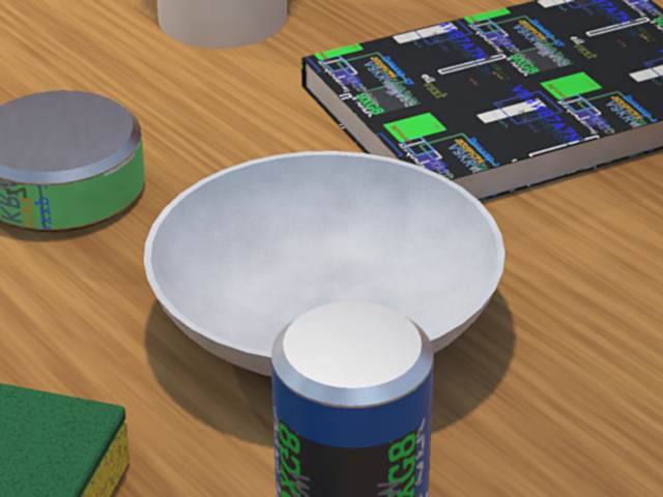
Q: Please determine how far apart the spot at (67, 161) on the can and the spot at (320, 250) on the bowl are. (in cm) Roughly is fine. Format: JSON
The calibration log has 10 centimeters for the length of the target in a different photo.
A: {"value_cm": 13}
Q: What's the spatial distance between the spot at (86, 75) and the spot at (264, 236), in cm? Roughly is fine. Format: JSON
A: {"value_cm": 20}
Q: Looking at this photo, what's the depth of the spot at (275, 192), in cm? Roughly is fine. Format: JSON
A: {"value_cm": 84}
